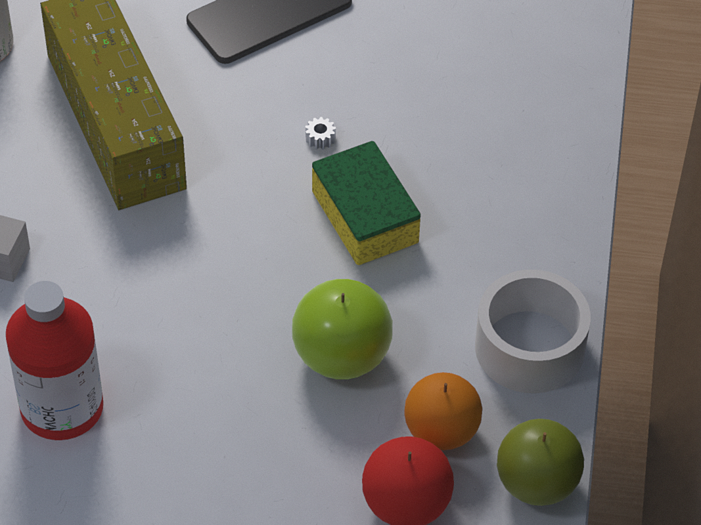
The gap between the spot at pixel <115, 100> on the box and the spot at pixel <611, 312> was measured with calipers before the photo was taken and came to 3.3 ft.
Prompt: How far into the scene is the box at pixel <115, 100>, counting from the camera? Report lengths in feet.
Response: 6.3

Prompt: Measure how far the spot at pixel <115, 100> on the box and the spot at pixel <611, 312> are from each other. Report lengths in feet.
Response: 3.3

